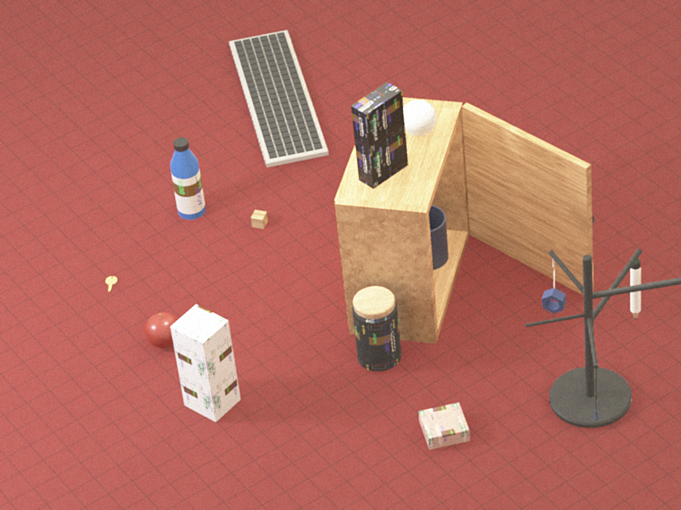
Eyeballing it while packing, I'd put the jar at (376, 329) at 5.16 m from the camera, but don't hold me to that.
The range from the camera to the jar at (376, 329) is 4.46 m.
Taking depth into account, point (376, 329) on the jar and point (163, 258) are 0.57 m apart.
